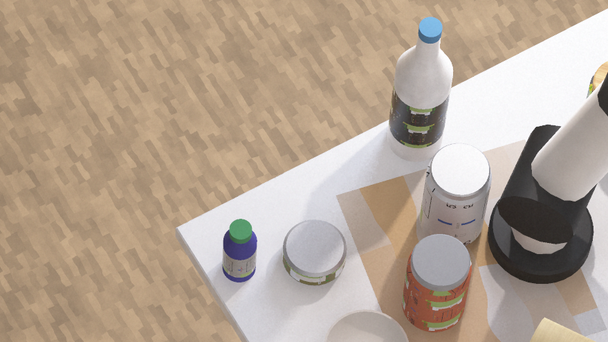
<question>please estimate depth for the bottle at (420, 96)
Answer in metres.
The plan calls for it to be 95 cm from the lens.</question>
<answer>4.1 meters</answer>
